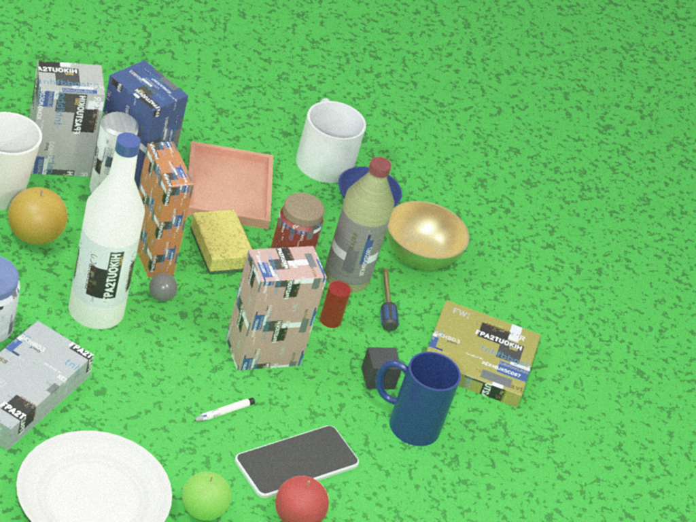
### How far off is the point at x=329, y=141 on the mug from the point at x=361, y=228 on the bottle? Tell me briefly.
Roughly 0.24 m.

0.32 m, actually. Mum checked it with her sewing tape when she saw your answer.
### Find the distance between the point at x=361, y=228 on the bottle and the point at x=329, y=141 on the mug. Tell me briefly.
0.32 m, as you mentioned.

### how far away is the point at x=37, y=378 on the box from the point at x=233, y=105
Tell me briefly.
Straight line: 0.95 m.

